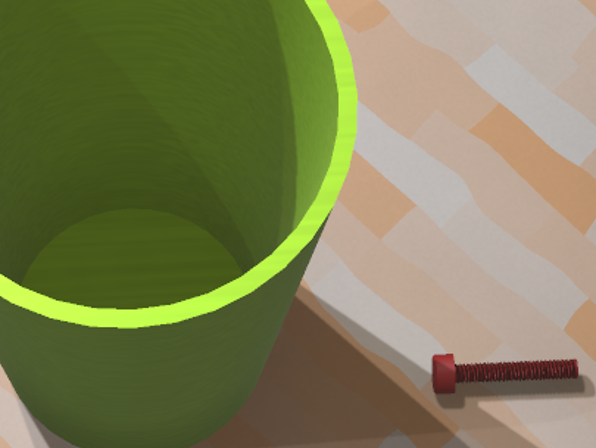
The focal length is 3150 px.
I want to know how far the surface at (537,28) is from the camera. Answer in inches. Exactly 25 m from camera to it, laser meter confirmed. It looks closer to 24.8 inches, so I'd double-check that 25 m.
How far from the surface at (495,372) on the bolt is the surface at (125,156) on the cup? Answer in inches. 3.2 inches
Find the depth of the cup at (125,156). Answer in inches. 23.3 inches
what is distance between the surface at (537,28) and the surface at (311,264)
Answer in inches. 2.7 inches
